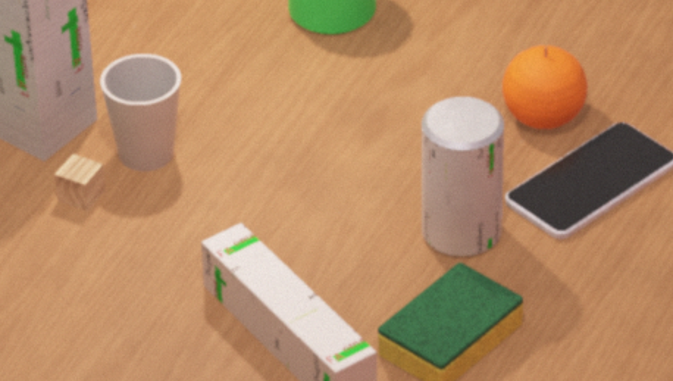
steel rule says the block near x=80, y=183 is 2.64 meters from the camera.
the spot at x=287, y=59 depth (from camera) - 2.81 meters
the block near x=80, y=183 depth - 2.64 meters
